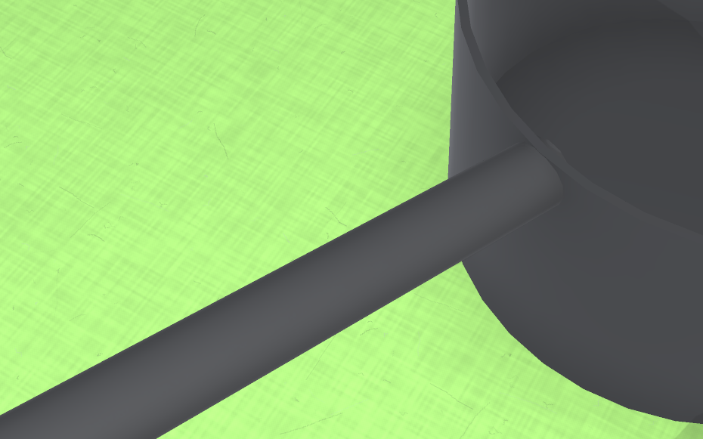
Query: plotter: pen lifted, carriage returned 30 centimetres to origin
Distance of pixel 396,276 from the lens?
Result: 30 centimetres.
